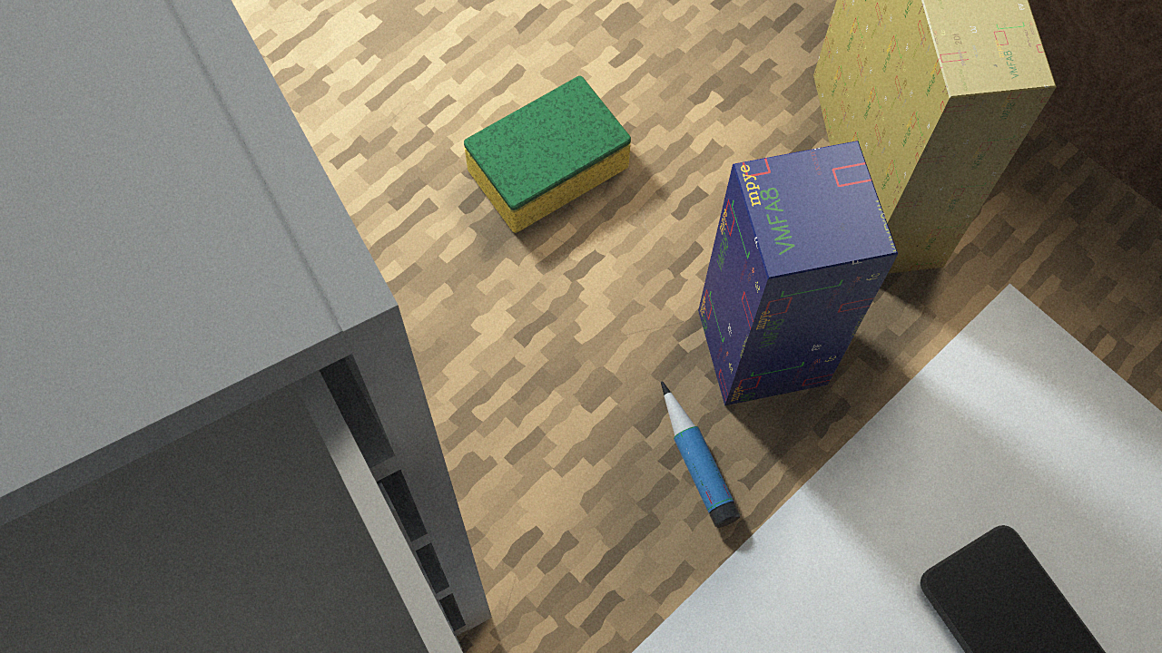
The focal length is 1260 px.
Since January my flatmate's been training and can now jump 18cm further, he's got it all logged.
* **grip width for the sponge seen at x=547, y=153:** 7.2cm
